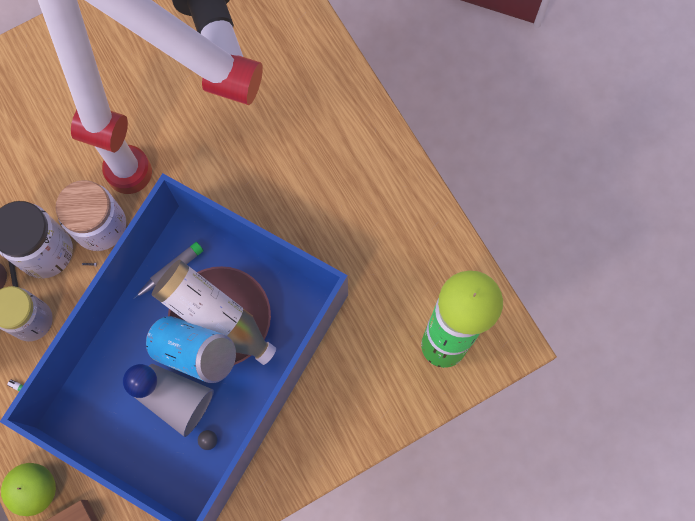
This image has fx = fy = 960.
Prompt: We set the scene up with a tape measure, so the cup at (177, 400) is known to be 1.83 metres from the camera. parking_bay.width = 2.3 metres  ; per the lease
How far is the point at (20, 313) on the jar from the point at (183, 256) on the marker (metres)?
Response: approximately 0.34 metres

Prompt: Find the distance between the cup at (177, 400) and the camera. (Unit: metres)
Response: 1.83 metres

